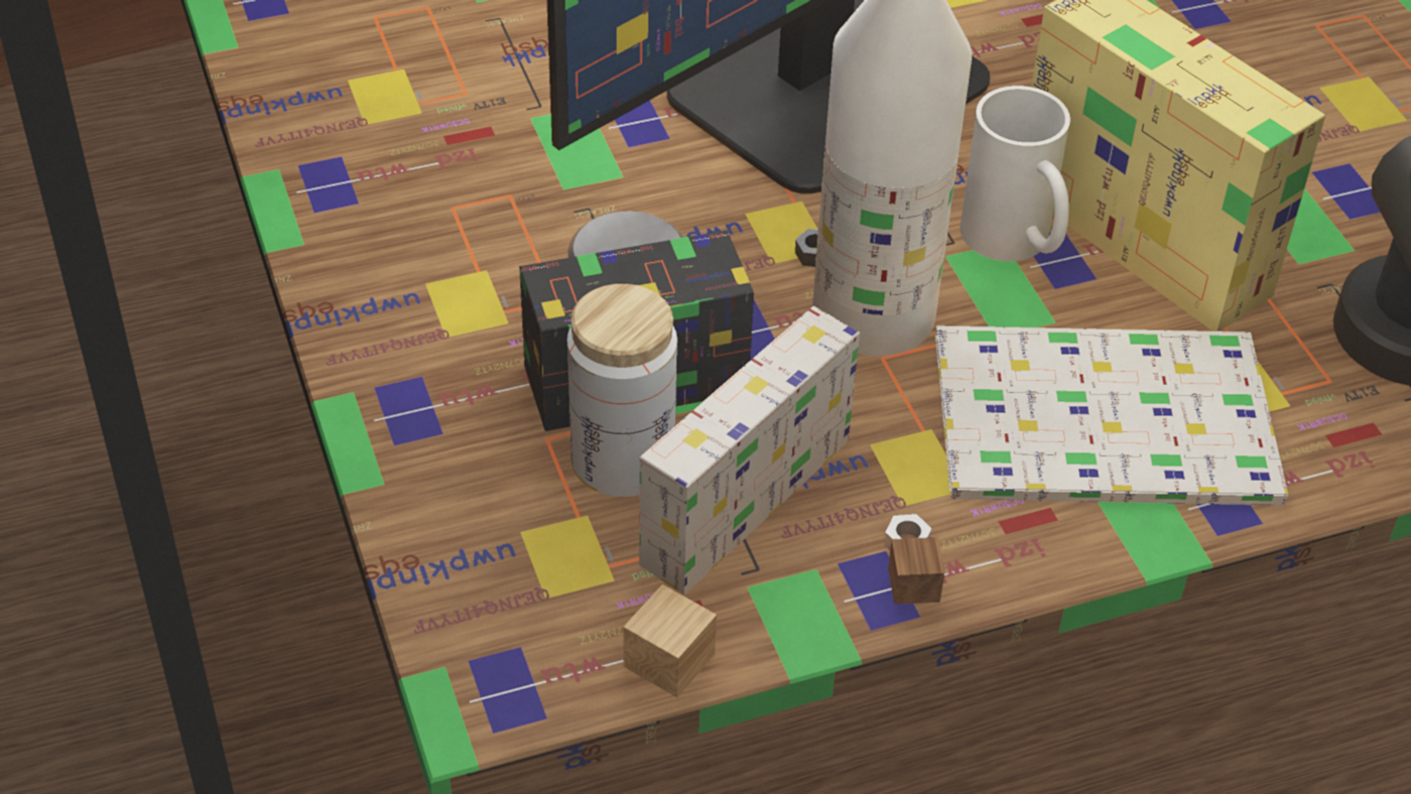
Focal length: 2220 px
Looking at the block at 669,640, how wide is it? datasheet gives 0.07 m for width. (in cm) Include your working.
Real size = 7.0 cm (as stated)
Answer: 7.0 cm
